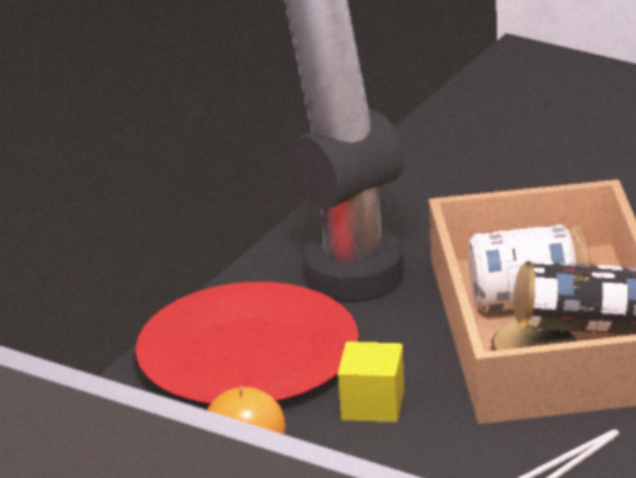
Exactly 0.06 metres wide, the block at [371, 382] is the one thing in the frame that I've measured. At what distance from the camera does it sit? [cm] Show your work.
Actual span ≈ 6.0 cm (from the question)
Edges: (339, 382), (403, 382)
Span in the image = 403 - 339 = 64 px
Focal length ≈ 2550 px
Depth = focal length · actual span / span in the image = 2550 · 6.0 / 64 = 239.1 cm
